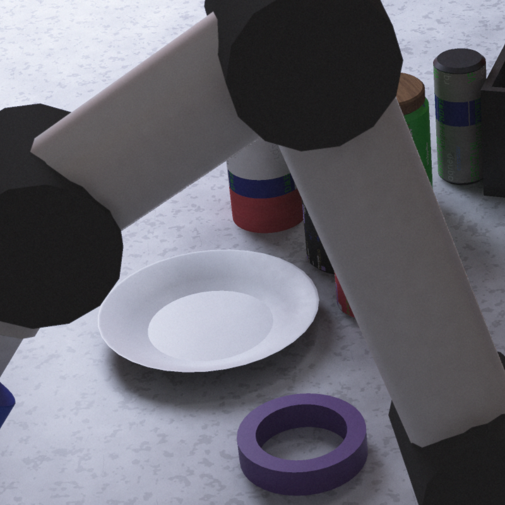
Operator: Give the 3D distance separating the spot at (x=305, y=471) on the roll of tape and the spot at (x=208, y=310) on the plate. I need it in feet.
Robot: roughly 1 ft
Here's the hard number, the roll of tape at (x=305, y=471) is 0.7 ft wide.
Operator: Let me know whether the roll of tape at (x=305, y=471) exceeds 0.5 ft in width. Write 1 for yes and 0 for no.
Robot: 1
